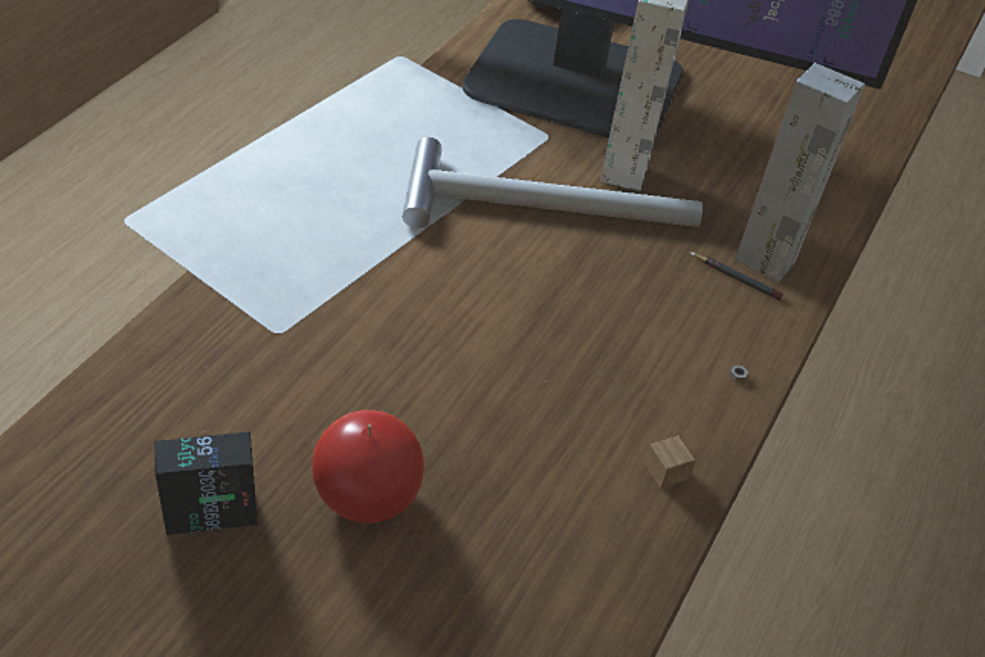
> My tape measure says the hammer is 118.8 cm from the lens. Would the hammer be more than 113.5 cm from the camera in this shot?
yep
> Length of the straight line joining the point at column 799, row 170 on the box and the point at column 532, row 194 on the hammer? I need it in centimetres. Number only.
26.7
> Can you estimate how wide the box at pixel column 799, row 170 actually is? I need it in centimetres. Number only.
5.3
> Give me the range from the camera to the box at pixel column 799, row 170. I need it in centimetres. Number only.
105.6
